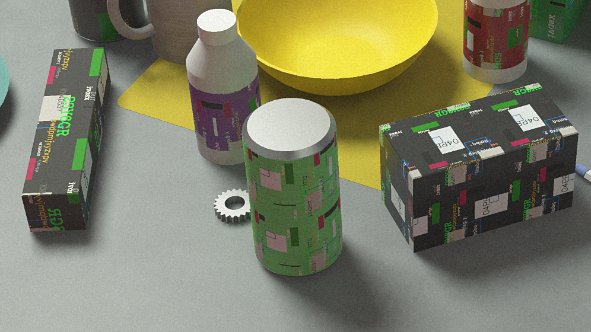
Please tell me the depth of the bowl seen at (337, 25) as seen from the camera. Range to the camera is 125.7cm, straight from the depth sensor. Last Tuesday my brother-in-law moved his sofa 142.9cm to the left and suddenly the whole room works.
125.7cm.
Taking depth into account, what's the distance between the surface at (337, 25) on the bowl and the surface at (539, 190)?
28.8cm.
